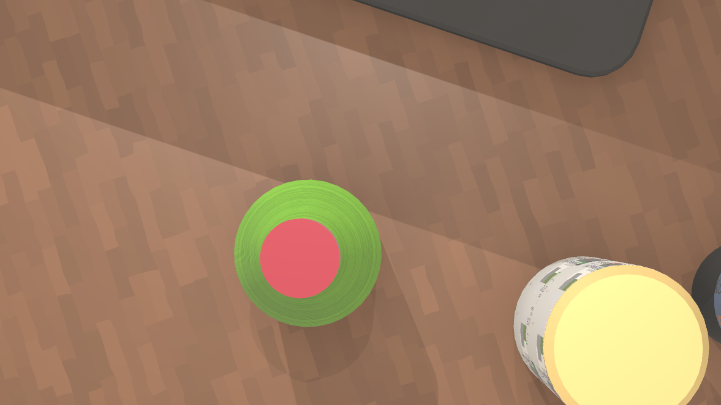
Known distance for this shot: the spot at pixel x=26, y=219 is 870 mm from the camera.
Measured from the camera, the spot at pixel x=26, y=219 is 870 mm away.
